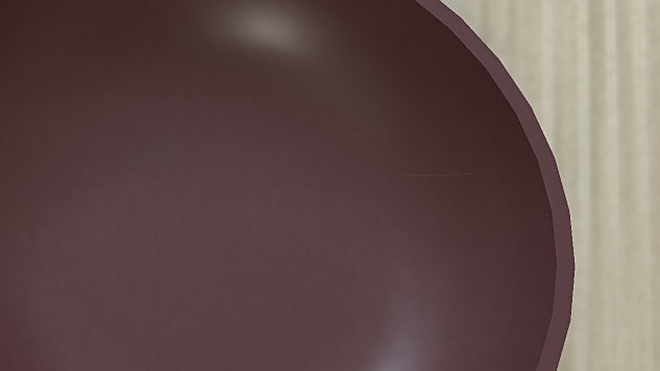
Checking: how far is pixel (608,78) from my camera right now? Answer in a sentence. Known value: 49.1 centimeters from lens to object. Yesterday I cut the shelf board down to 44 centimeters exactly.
It's 49.1 centimeters away.
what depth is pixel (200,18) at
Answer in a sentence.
The depth is 46.2 centimeters.
